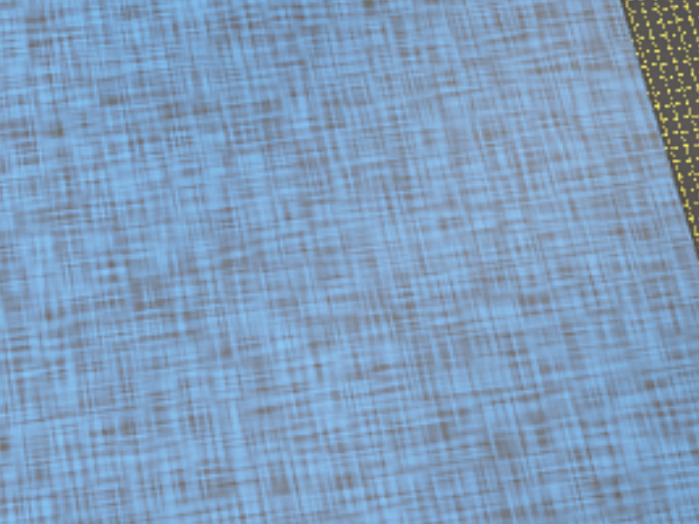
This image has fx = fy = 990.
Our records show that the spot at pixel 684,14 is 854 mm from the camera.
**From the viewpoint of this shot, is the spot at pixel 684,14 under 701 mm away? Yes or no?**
no

